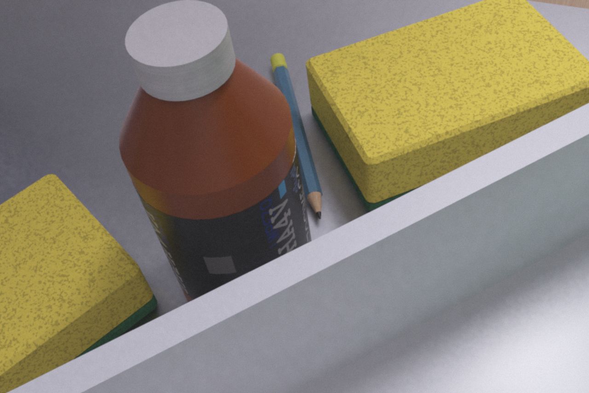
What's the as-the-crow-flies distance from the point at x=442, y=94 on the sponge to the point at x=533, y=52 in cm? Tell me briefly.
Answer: Approximately 4.8 cm.
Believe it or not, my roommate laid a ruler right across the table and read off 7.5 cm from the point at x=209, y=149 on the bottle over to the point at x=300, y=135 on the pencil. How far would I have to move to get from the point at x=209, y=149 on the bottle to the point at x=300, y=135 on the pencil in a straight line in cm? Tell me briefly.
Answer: 7.5 cm
